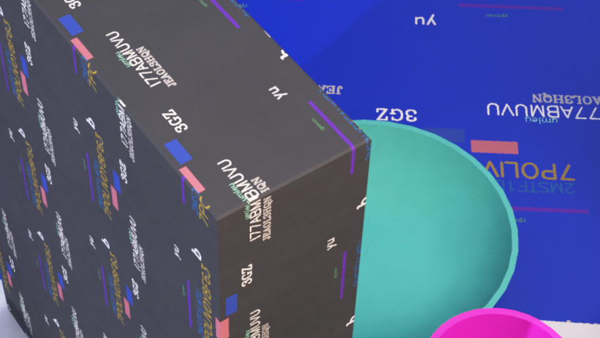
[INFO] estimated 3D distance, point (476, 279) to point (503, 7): 0.22 m.
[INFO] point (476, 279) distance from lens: 0.71 m.
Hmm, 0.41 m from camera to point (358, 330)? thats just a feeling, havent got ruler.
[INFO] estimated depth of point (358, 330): 0.7 m.
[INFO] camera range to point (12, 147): 0.55 m.
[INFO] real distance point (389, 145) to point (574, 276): 0.12 m.
